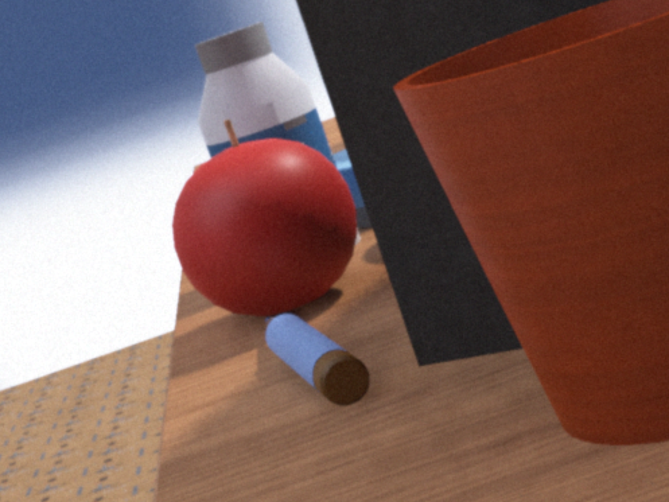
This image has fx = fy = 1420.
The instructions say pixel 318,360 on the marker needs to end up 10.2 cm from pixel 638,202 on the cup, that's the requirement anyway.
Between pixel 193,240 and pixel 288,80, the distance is 11.7 cm.
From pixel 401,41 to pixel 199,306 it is 24.5 cm.
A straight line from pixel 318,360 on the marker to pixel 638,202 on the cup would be 14 cm long.
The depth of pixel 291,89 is 58.6 cm.
